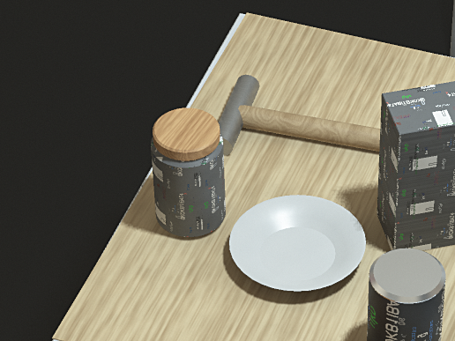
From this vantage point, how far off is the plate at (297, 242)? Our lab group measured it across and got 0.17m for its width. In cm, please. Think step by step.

True size ≈ 17.0 cm (your figure)
Opposite edges: (229, 243), (365, 243)
Size in the image = 365 - 229 = 136 px
Focal length ≈ 1990 px
Depth = focal length × true size / size in the image = 1990 × 17.0 / 136 = 248.8 cm
